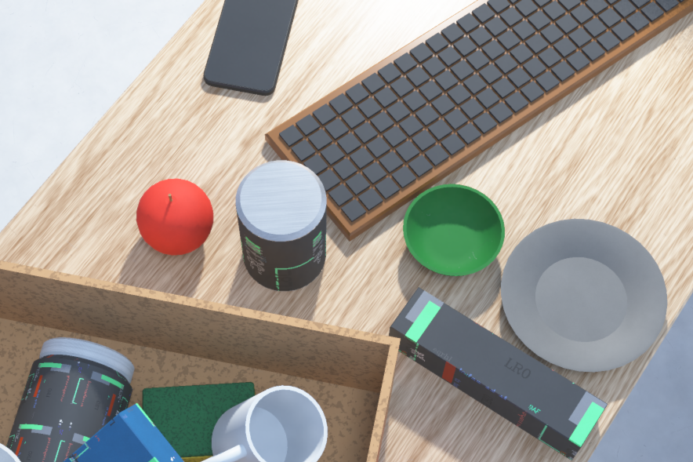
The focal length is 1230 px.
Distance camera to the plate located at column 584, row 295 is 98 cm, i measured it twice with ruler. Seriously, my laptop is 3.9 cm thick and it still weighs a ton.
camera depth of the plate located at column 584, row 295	98 cm.
